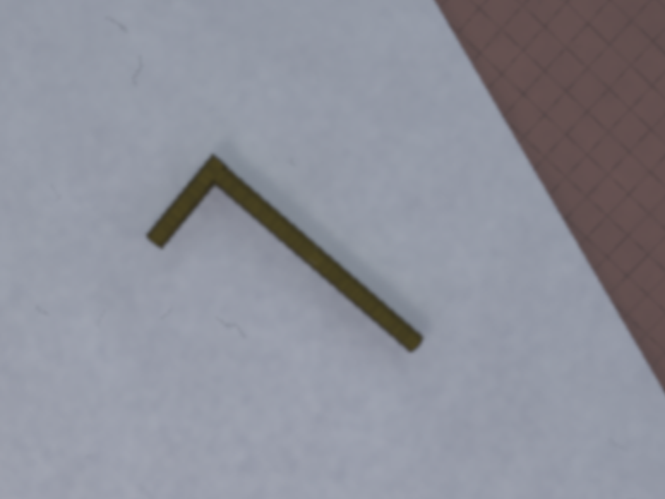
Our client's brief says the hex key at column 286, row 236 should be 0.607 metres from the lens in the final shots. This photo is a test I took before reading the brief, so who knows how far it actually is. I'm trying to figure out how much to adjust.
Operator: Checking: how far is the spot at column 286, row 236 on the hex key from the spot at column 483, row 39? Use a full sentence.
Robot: The 3D distance between the spot at column 286, row 236 on the hex key and the spot at column 483, row 39 comes to 0.074 metres.
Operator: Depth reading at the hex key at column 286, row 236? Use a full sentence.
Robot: Along the camera's viewing axis, the hex key at column 286, row 236 is 0.271 metres out.
